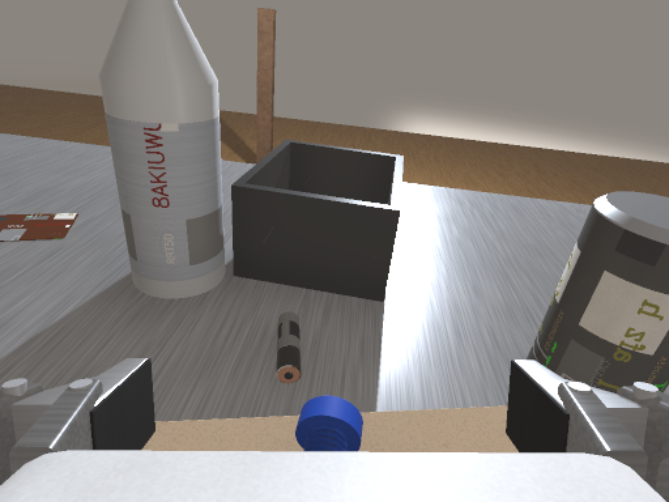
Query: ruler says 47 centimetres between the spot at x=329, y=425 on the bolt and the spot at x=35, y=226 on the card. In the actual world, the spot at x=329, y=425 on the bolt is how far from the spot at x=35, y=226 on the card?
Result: 47 centimetres
